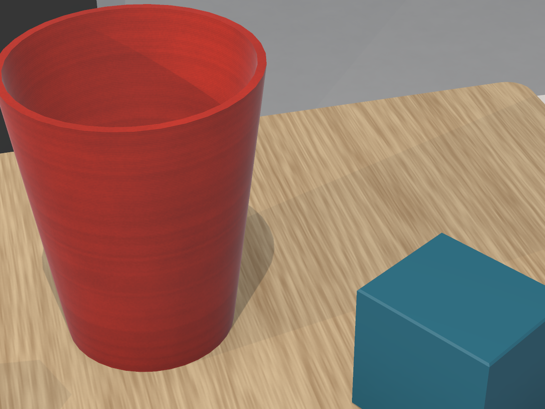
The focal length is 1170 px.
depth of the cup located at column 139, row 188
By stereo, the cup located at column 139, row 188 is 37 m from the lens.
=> About 36.7 cm, going by the photo. Is 37 m a typo?
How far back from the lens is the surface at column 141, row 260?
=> Roughly 38.8 cm from the viewpoint.
